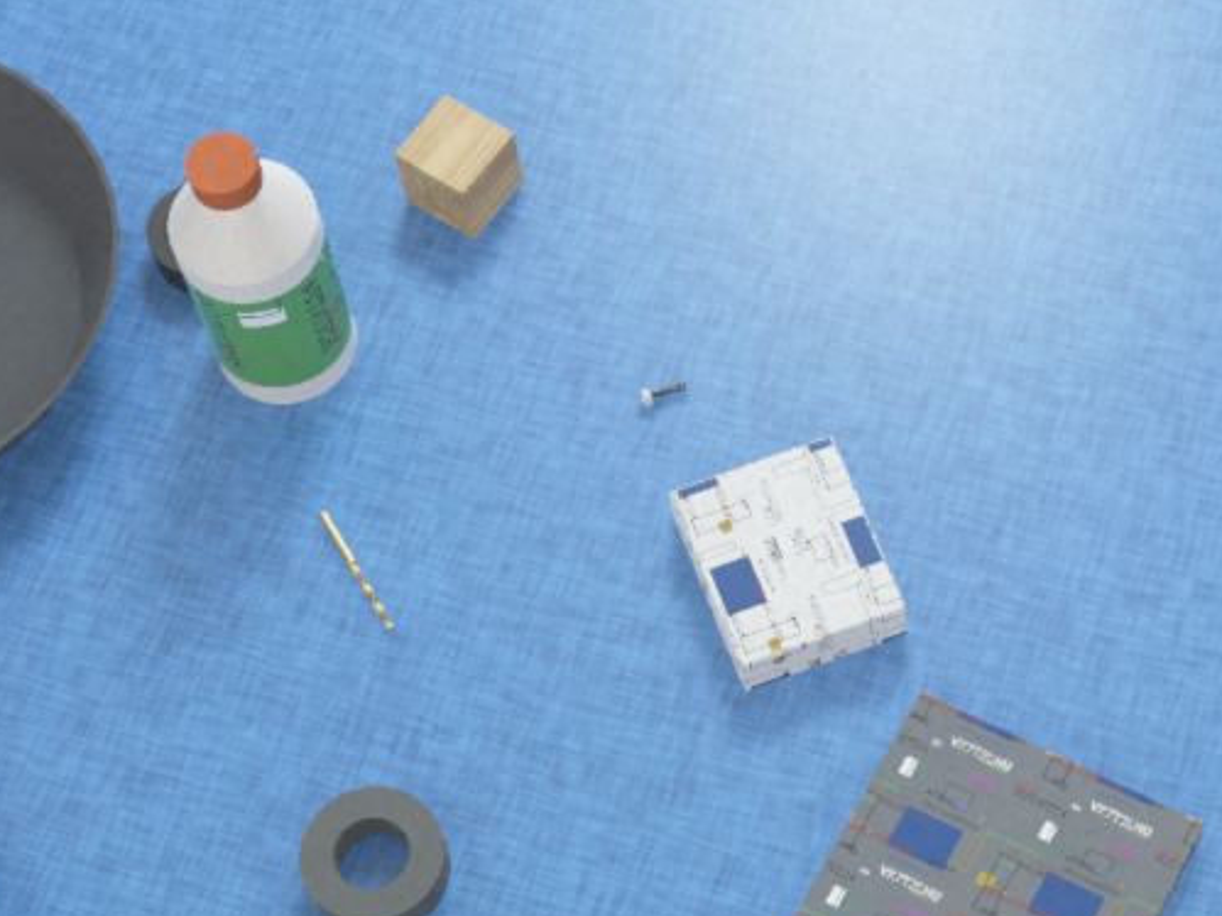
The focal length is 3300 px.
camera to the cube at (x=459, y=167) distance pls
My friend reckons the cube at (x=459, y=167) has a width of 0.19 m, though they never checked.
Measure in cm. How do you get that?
Physical span ≈ 5.0 cm
Edge pixels: (416, 131), (503, 202)
Span in the image = √((503 − 416)² + (202 − 131)²) = 112 px
Distance = focal length × physical span ÷ span in the image = 3300 × 5.0 ÷ 112 = 147.3 cm
